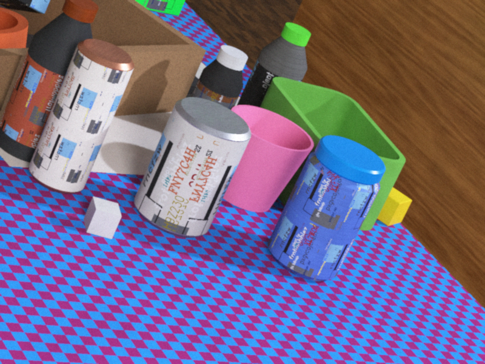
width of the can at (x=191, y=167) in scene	0.07 meters.
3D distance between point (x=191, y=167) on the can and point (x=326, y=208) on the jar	0.13 meters.
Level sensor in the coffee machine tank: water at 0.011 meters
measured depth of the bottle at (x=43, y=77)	1.45 meters.
